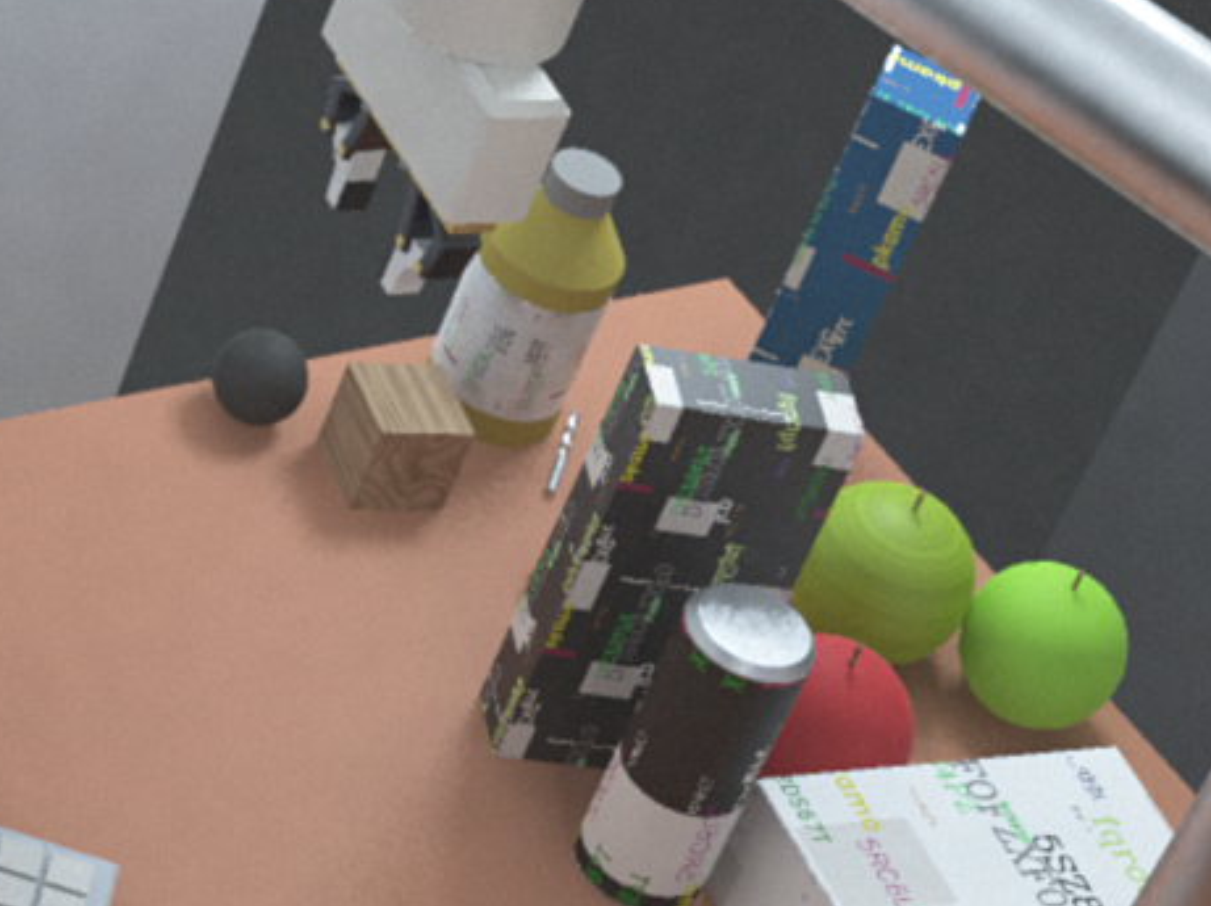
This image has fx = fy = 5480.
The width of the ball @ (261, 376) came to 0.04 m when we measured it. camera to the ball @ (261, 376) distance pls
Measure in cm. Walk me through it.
True size = 4.0 cm (from the question)
Edges: (214, 376), (308, 376)
Size in pixels = 308 − 214 = 94 px
Distance from the camera = focal length × true size ÷ size in pixels = 5480 × 4.0 ÷ 94 = 233.2 cm
